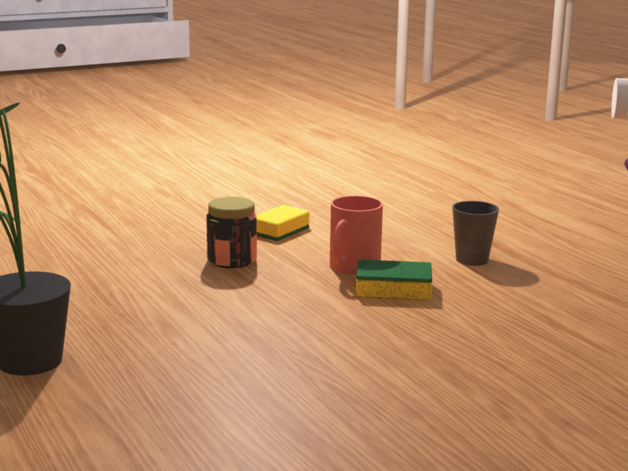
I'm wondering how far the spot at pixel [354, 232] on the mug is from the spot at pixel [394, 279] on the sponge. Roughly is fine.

0.1 m

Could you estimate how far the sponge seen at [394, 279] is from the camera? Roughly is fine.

1.6 m

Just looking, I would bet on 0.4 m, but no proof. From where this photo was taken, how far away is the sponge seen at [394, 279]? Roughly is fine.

1.6 m

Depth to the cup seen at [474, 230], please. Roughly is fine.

1.7 m

